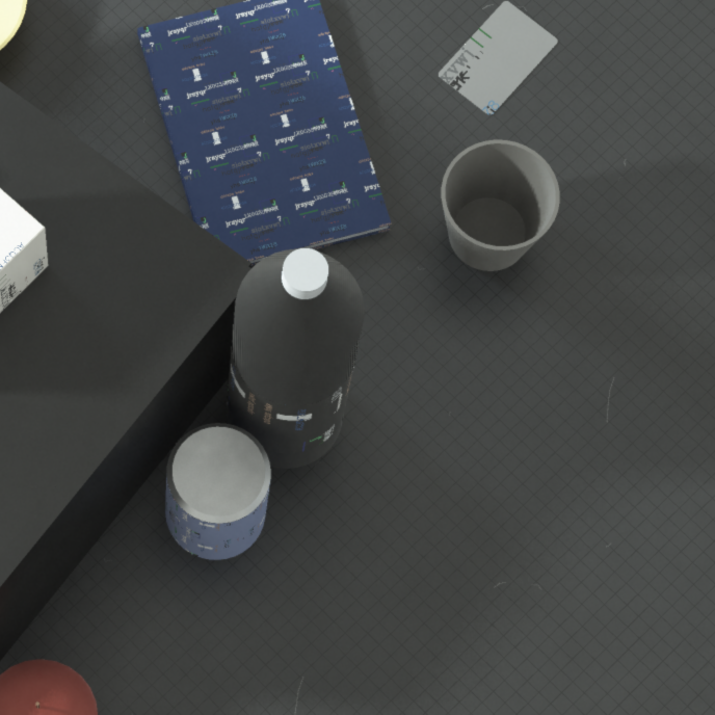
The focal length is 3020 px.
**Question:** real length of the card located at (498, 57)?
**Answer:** About 0.08m, I think.

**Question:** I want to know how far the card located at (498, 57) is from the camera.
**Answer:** Close to 2.37m.

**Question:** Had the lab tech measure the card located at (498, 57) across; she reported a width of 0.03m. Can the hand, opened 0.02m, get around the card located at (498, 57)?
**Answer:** nope

